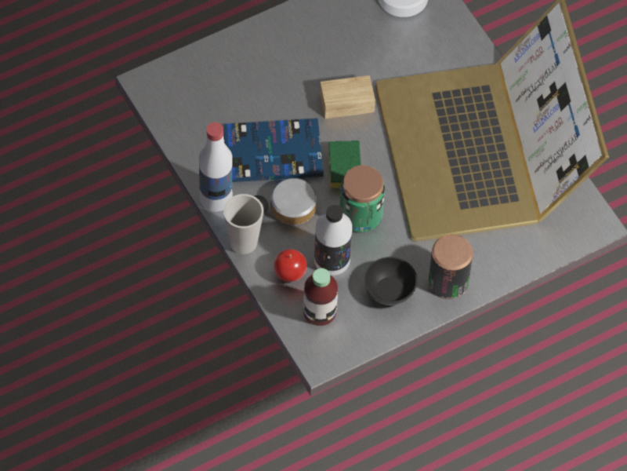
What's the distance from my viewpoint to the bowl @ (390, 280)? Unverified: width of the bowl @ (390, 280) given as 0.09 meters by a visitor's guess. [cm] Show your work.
Real span ≈ 9.5 cm
Edges: (364, 281), (417, 281)
Apparent span = 417 − 364 = 53 px
Focal length ≈ 2800 px
Depth = focal length × real span ÷ apparent span = 2800 × 9.5 ÷ 53 = 501.9 cm
